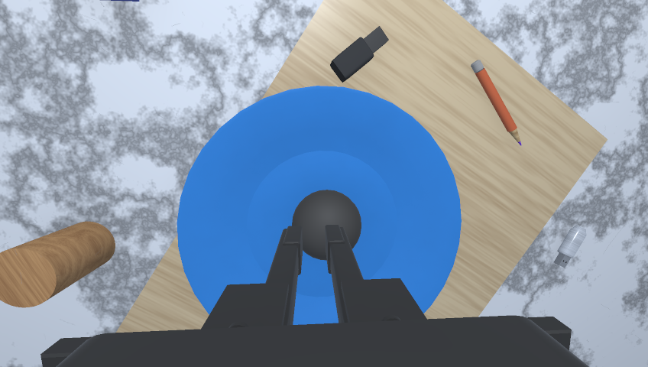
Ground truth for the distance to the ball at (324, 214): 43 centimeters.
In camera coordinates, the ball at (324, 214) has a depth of 43 centimeters.
